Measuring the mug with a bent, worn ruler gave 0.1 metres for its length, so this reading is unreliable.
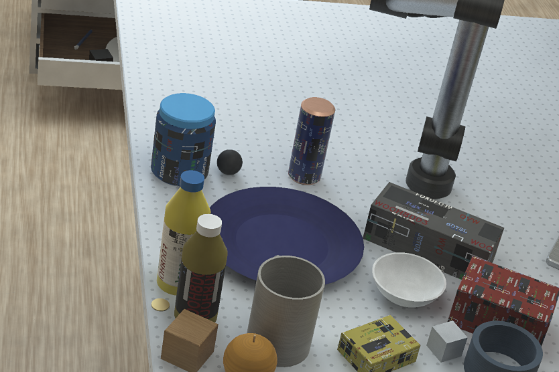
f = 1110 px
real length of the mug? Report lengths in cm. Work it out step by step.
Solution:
Distance from the camera ≈ 139.0 cm
Edges: (275, 349), (296, 257)
Size in the image = √((296 − 275)² + (349 − 257)²) = 94 px
True size = distance from the camera × size in the image / focal length = 139.0 × 94 / 1110 = 11.8 cm
